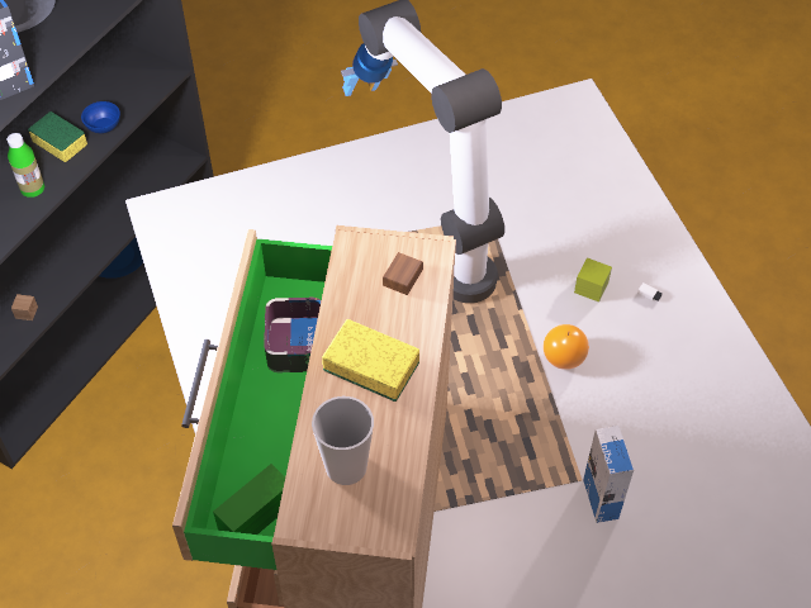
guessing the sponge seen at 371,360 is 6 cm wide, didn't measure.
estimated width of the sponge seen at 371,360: 8 cm
